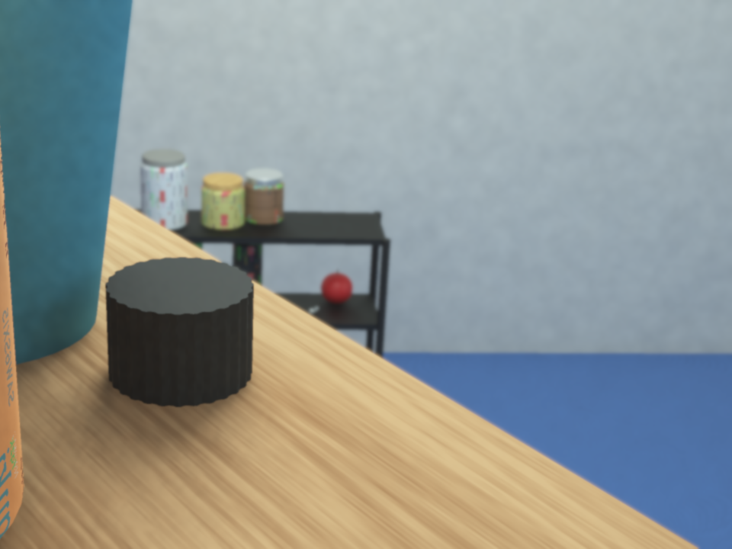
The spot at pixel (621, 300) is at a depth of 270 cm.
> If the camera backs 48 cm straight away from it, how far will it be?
318 cm.
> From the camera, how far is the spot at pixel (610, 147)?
255.3 cm.
